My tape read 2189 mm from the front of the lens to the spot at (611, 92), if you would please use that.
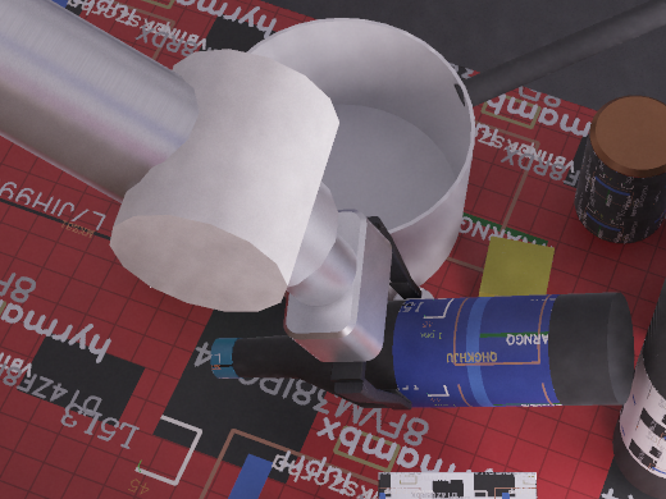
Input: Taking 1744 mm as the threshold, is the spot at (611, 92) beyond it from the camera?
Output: yes
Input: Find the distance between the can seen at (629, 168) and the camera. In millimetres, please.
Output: 1298 mm
